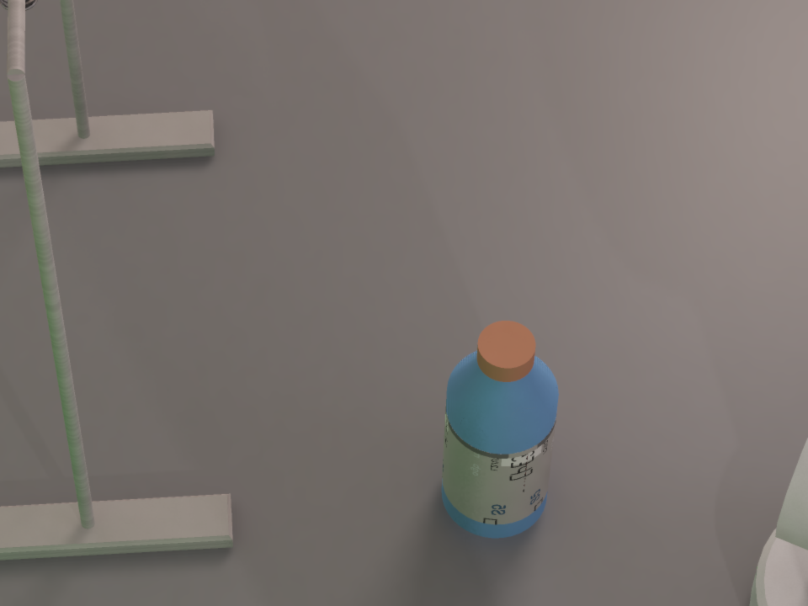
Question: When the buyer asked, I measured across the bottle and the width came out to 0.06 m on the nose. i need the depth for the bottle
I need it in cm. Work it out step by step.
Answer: Physical span = 6.0 cm (given)
Opposite edges: (444, 424), (554, 434)
Span in pixels = sqrt((554 - 444)^2 + (434 - 424)^2) = 110 px
Focal length ≈ 2630 px
Distance = focal length * physical span / span in pixels = 2630 * 6.0 / 110 = 143.5 cm
